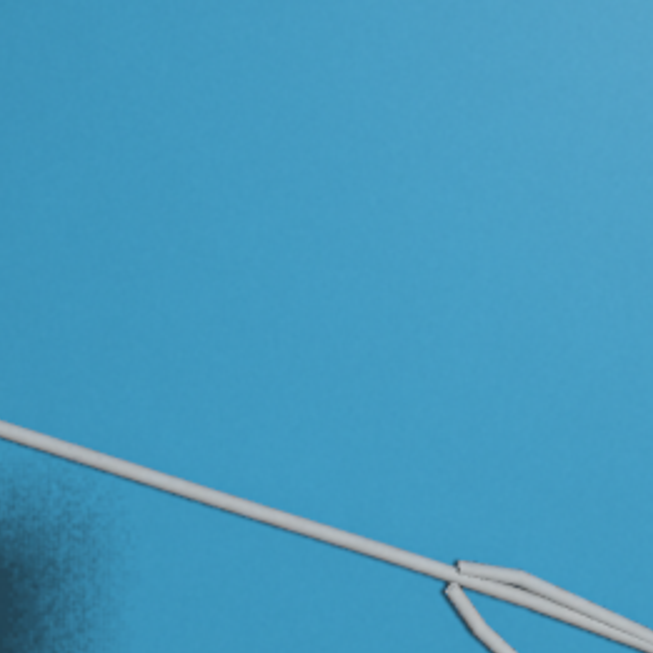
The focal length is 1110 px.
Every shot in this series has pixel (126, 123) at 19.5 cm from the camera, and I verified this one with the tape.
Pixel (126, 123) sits 19.5 cm from the camera.
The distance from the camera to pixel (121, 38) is 19.3 cm.
